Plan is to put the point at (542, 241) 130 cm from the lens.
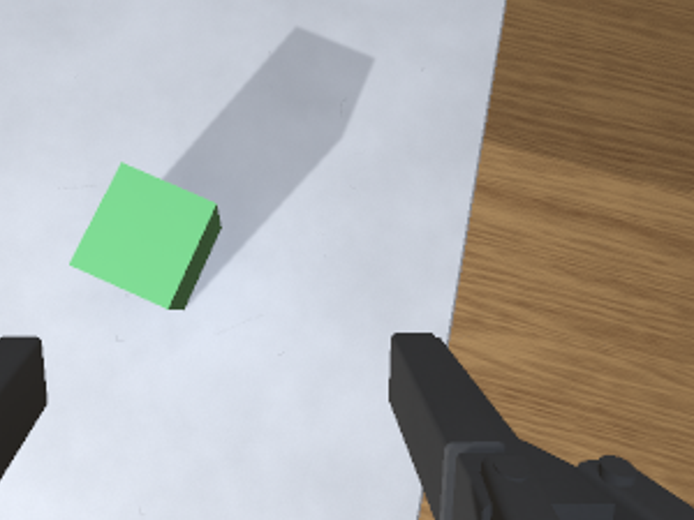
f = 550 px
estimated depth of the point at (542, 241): 112.7 cm
